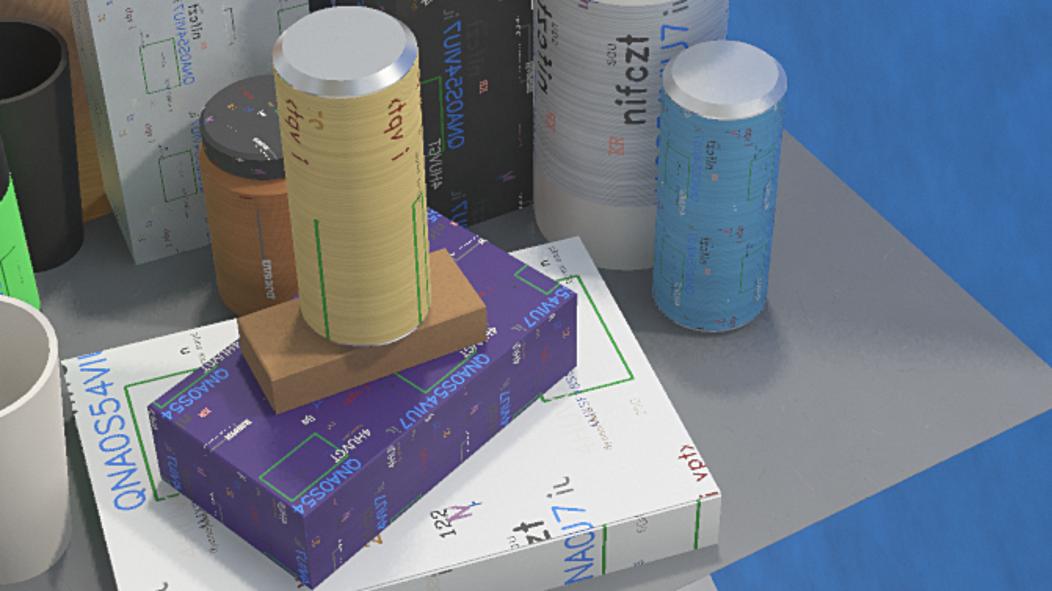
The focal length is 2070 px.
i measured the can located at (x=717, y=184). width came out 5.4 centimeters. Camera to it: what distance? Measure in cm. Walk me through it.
Actual size ≈ 5.4 cm (as stated)
Edges: (658, 183), (777, 189)
Apparent size = √((777 - 658)² + (189 - 183)²) = 119 px
Distance from the camera = focal length · actual size / apparent size = 2070 · 5.4 / 119 = 93.9 cm
